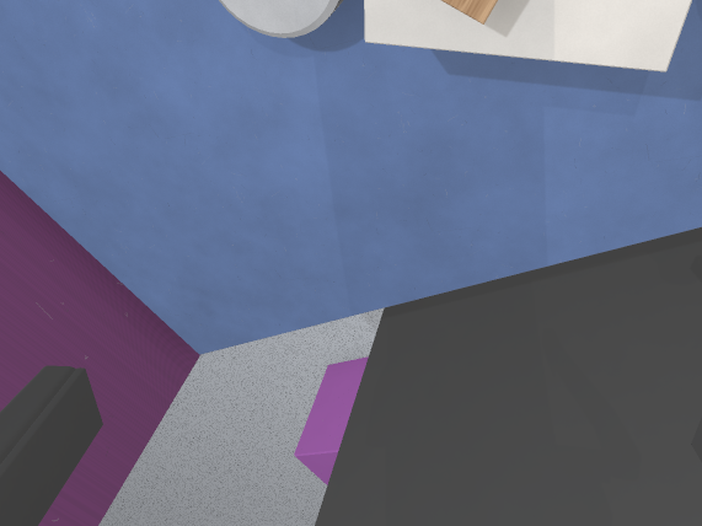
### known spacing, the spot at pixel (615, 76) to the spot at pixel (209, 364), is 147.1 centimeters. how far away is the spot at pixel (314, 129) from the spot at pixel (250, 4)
I get 7.8 centimeters.

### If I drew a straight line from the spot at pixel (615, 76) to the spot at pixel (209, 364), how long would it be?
It's 147.1 centimeters, as stated.

